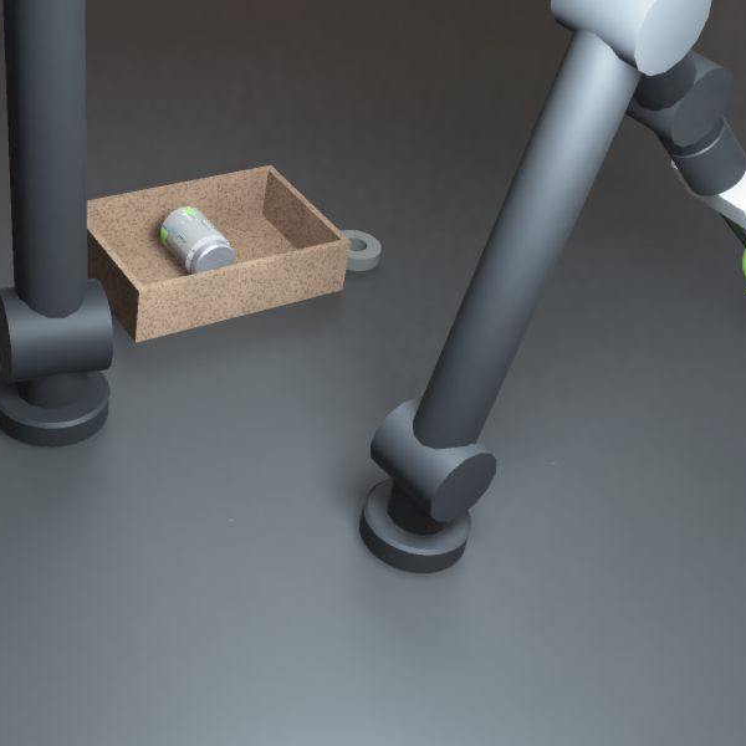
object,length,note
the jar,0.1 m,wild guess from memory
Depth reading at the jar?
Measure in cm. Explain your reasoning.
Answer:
Actual size ≈ 9.6 cm
Opposite edges: (170, 215), (218, 268)
Apparent size = √((218 − 170)² + (268 − 215)²) = 72 px
Focal length ≈ 1310 px
Distance from the camera = focal length × actual size ÷ apparent size = 1310 × 9.6 ÷ 72 = 174.7 cm
